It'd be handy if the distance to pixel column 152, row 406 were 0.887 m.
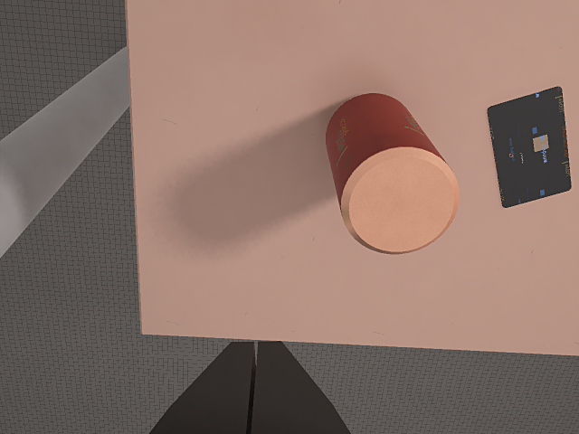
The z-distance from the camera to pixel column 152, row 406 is 1.727 m.
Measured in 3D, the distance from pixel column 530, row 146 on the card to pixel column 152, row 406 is 1.56 m.
